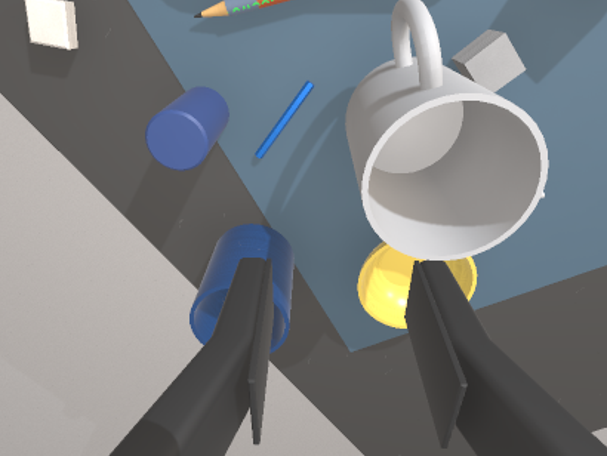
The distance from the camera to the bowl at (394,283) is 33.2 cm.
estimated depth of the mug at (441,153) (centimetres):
27.6
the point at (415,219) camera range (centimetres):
22.6
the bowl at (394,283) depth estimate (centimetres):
33.2
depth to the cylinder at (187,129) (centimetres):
21
